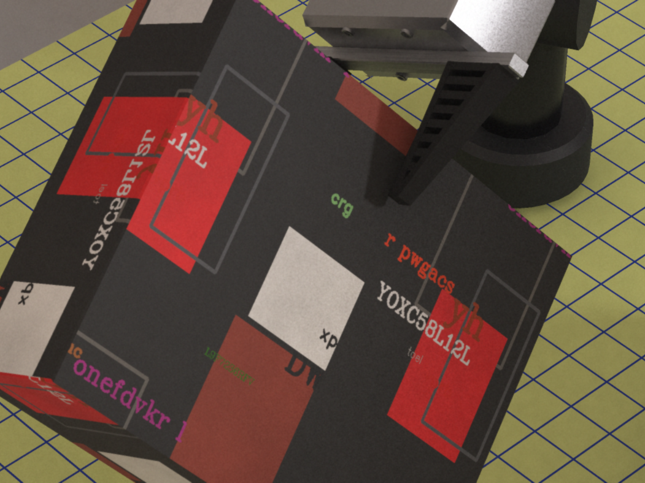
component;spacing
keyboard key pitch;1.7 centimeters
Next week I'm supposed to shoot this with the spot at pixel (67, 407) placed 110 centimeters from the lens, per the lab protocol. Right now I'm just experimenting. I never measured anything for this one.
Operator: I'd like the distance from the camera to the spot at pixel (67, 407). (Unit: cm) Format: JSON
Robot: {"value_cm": 96.8}
